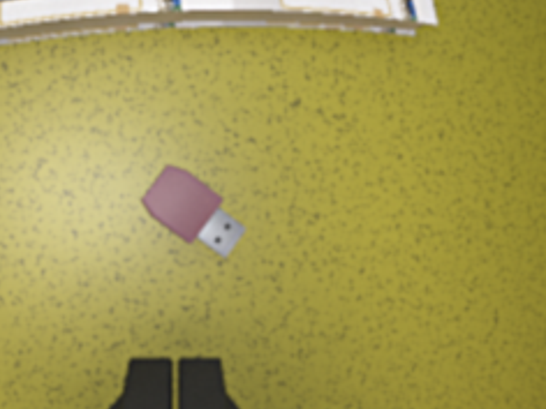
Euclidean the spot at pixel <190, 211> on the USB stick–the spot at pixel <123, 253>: 26 millimetres.
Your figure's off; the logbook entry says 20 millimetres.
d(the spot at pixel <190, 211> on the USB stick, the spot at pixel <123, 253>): 20 millimetres.
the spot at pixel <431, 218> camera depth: 140 millimetres.
